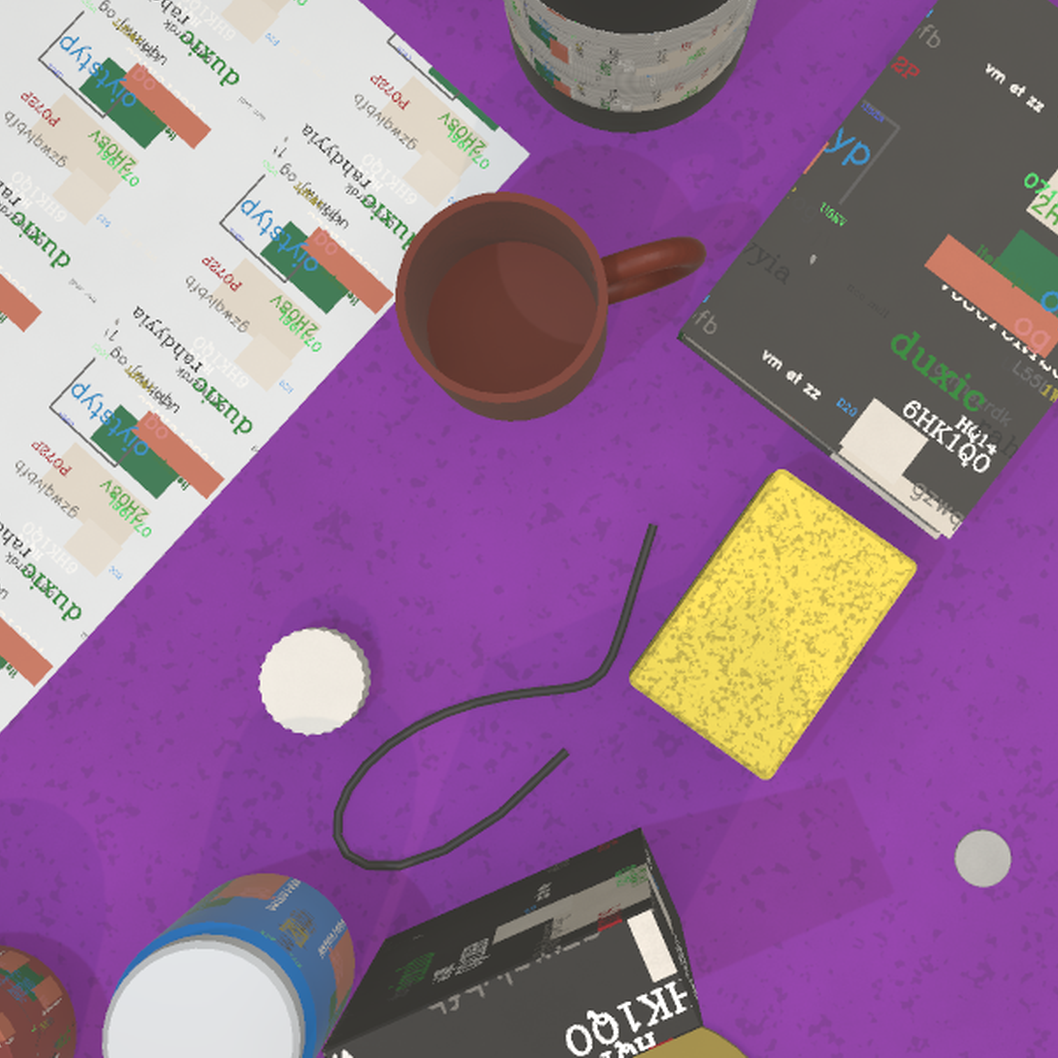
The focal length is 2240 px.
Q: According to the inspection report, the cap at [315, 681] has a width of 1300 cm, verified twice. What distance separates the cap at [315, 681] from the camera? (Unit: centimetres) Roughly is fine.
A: Approximately 78 cm
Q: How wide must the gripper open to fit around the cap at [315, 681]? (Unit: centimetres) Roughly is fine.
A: About 4 cm, going by the photo. Is 1300 cm a typo?
